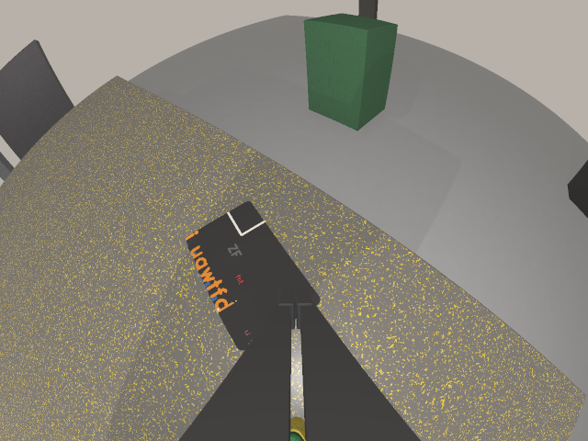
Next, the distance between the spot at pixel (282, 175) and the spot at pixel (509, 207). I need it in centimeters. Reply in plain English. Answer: The distance is about 161.1 cm.
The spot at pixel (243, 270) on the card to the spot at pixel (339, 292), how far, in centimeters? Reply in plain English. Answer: Just about 5.8 cm.
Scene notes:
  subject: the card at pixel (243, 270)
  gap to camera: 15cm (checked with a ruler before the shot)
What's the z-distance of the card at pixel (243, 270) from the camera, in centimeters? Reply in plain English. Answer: The camera is 15 cm from the card at pixel (243, 270).
